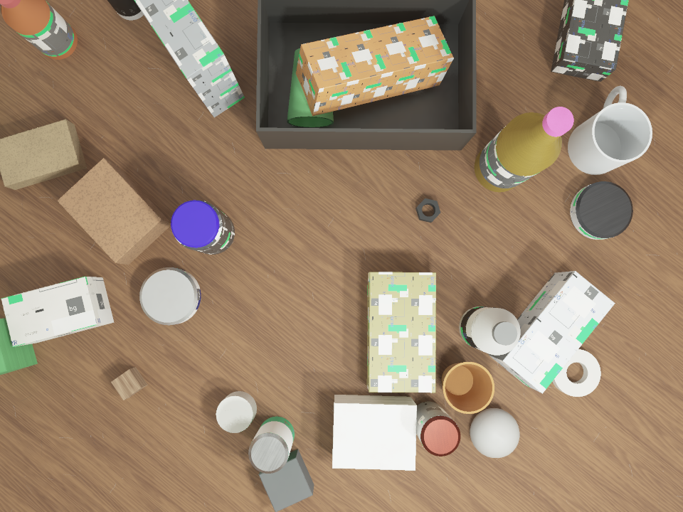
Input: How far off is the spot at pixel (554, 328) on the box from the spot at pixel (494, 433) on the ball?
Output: Estimated: 0.169 metres.
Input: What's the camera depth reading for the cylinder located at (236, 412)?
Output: 1.021 metres from the camera.
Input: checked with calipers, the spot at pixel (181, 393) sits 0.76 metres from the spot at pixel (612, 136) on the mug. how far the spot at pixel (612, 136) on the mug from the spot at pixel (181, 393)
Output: 0.76 metres
